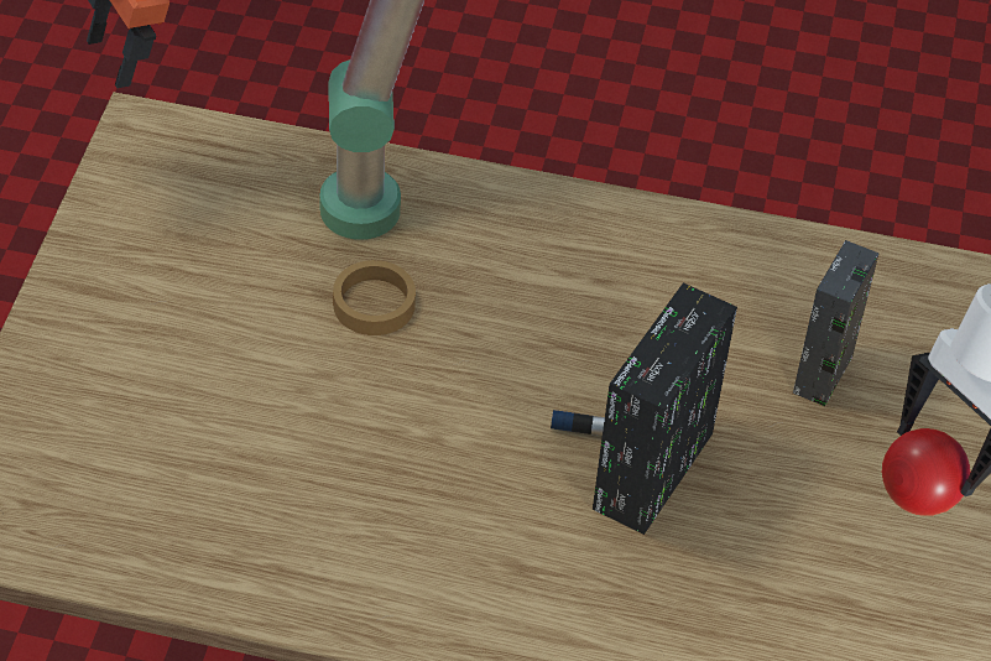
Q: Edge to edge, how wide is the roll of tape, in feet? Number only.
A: 0.3
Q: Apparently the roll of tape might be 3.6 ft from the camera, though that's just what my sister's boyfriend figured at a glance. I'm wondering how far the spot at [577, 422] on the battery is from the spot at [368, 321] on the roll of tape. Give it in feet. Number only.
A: 0.9
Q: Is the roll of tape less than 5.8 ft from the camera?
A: No.
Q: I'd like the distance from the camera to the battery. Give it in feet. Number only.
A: 8.4
